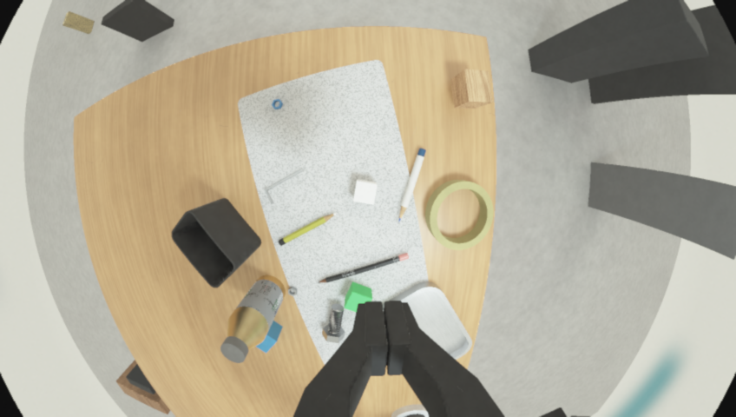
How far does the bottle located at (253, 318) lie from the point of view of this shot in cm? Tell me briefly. About 25.1 centimetres.
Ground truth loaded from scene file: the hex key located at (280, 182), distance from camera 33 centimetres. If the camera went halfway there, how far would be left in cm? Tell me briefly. Going by the figure you gave, it's 16.5 centimetres.
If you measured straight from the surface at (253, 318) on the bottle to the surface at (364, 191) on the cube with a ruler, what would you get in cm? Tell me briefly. It comes to 21.1 centimetres.
